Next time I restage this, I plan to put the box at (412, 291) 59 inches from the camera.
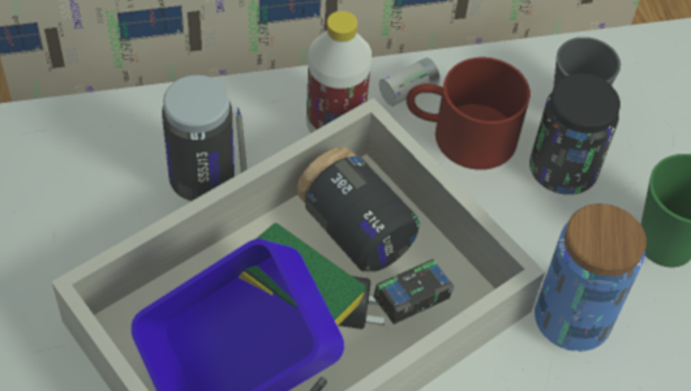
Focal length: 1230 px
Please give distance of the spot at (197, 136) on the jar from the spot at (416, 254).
10 inches
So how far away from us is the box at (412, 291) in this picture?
45.7 inches
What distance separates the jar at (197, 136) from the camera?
46.6 inches
